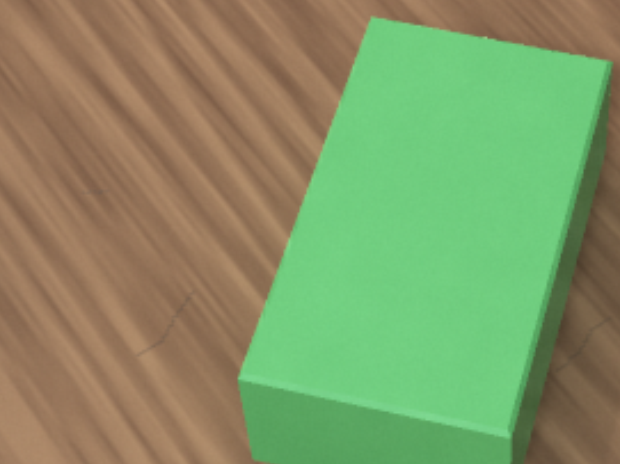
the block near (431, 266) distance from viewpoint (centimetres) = 36
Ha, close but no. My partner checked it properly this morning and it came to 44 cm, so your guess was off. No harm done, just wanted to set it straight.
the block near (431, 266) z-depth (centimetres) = 44
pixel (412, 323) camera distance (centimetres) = 43.2
